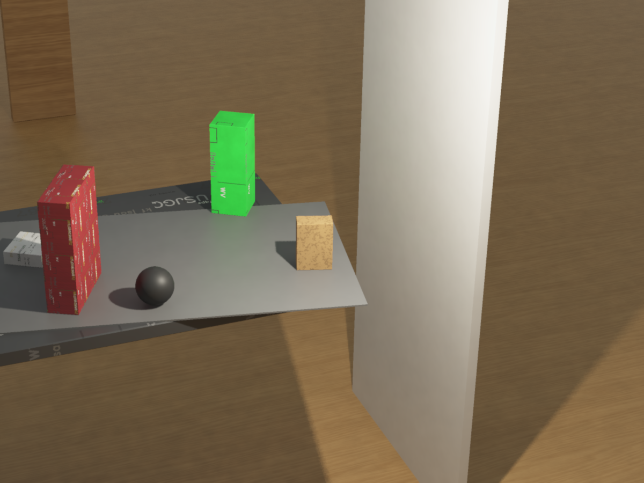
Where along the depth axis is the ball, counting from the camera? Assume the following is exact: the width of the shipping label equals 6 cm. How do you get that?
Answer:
Actual size ≈ 6.5 cm
Edges: (135, 285), (174, 285)
Size in pixels = 174 − 135 = 39 px
Focal length ≈ 1300 px
Depth = focal length × actual size ÷ size in pixels = 1300 × 6.5 ÷ 39 = 216.7 cm
